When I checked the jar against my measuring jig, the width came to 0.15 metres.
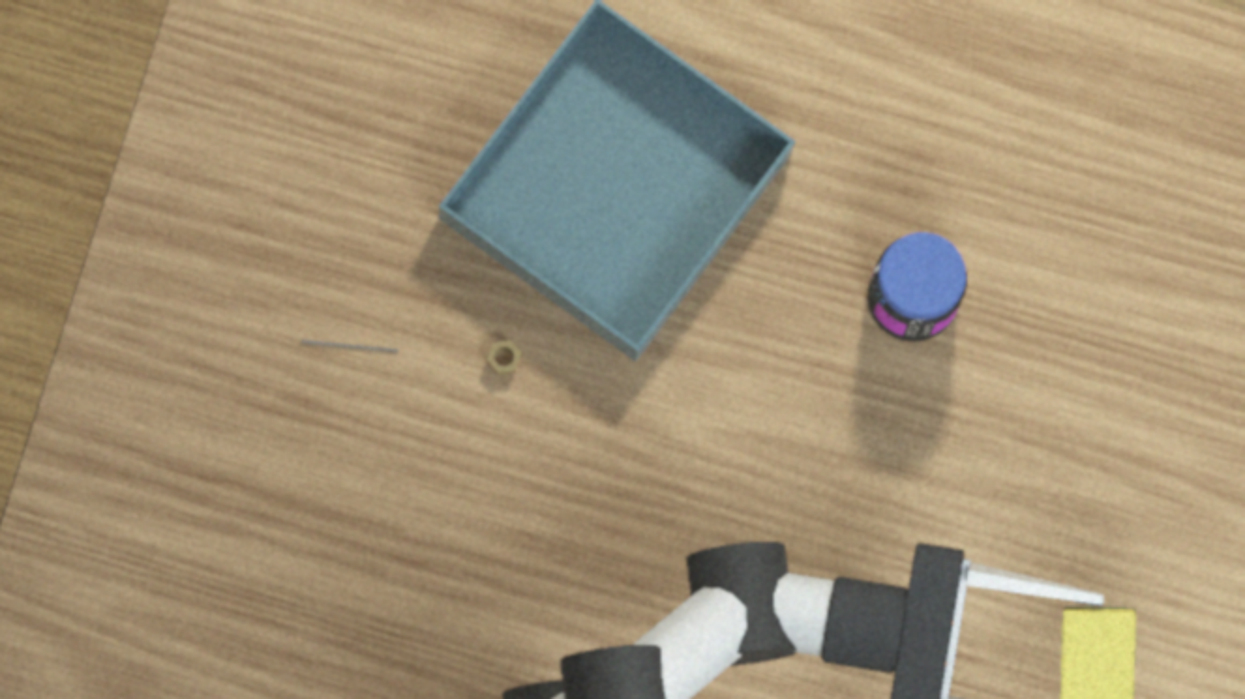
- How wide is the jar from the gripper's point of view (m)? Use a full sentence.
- The jar measures 0.15 metres across.
